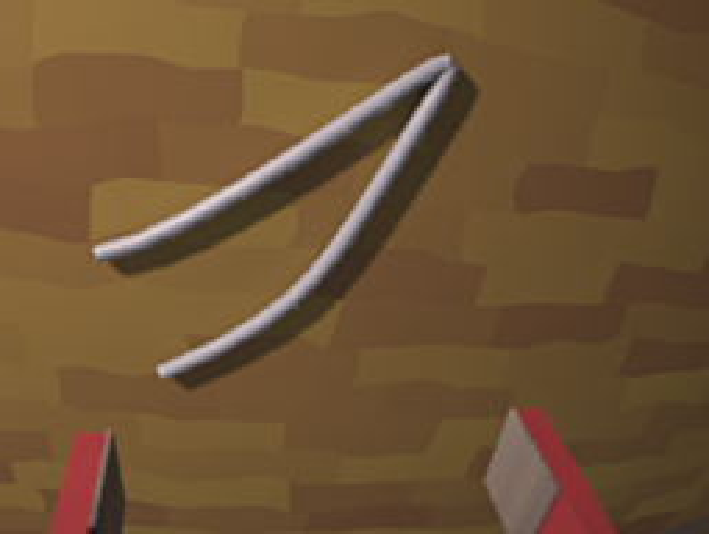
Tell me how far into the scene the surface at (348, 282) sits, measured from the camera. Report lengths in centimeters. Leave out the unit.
20.4
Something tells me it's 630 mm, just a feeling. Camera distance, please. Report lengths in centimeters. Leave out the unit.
20.4
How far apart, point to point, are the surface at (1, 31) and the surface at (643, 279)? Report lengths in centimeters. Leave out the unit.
25.7
